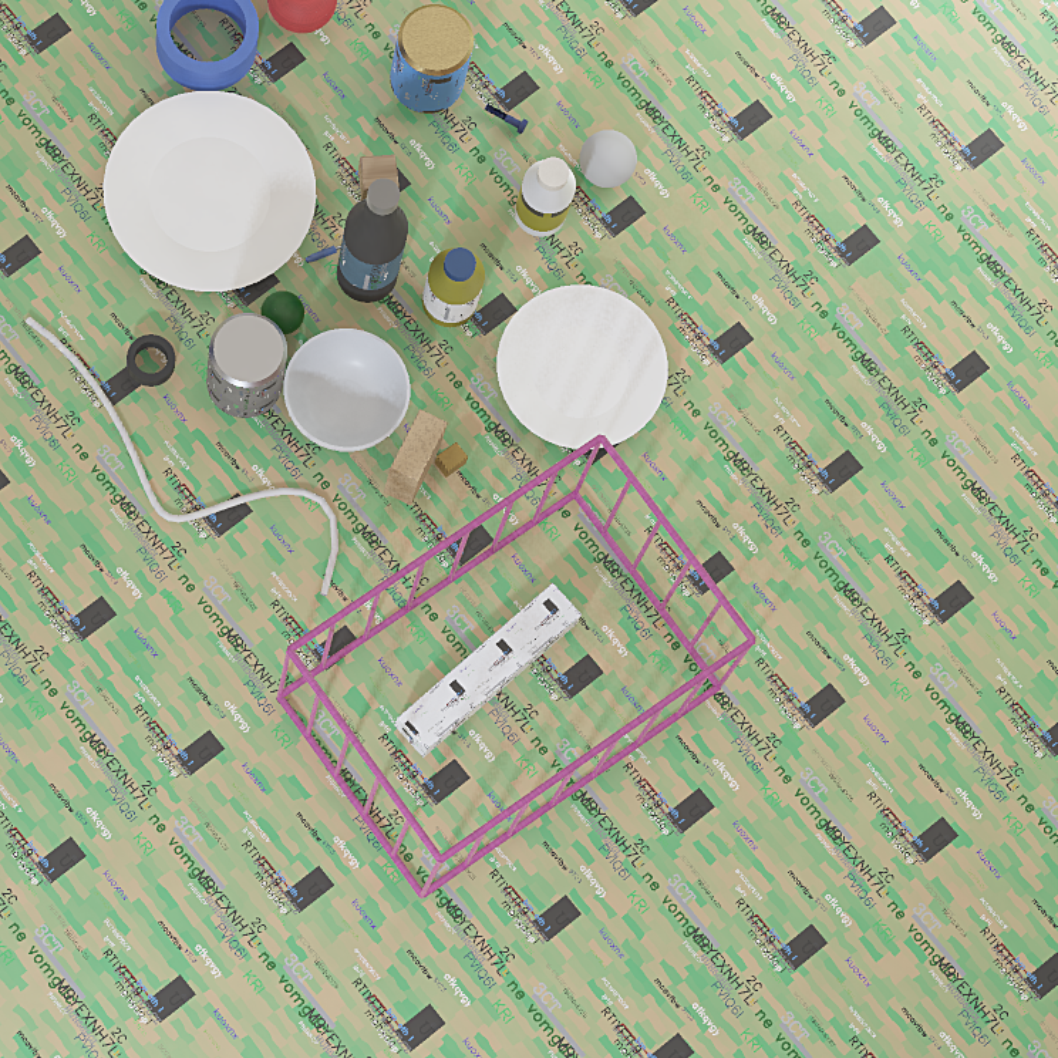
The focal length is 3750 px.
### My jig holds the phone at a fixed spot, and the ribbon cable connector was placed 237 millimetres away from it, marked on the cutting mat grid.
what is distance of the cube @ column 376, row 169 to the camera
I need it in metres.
roughly 3.66 meters

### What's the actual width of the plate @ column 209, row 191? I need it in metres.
roughly 0.21 meters

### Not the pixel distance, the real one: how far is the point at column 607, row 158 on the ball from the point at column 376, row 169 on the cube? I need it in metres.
roughly 0.23 meters

